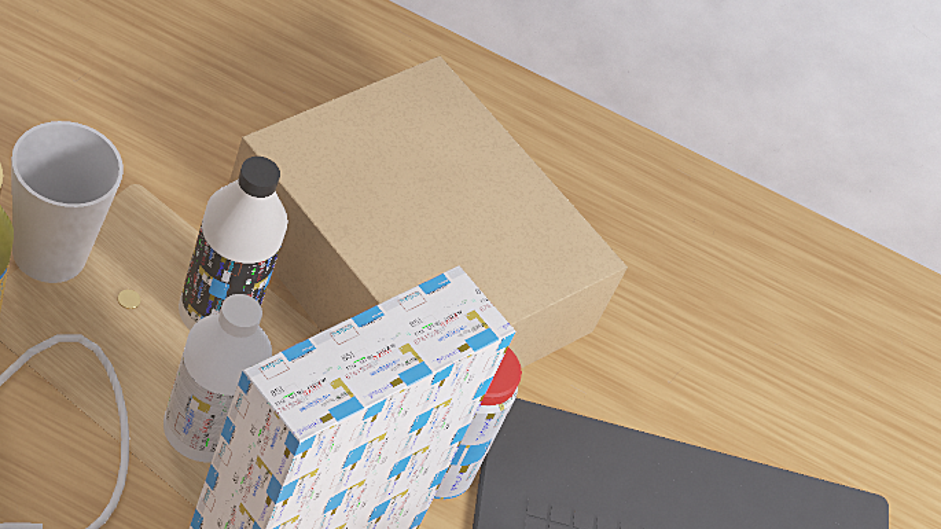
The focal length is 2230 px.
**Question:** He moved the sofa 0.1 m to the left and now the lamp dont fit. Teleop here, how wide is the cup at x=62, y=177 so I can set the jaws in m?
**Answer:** That'd be about 0.08 m.

